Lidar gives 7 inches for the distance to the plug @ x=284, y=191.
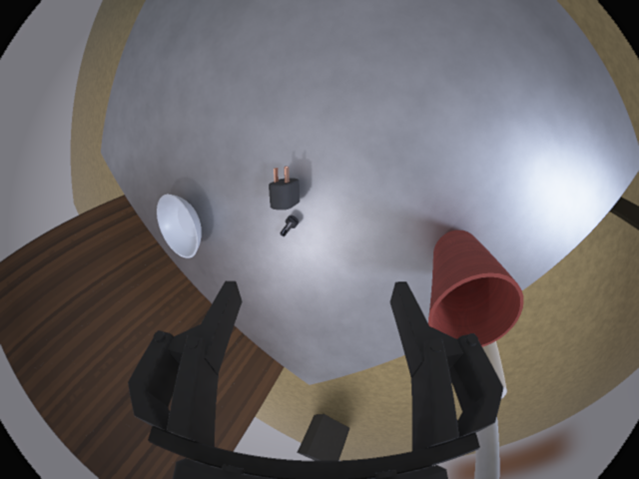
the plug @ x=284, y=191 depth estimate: 7 inches.
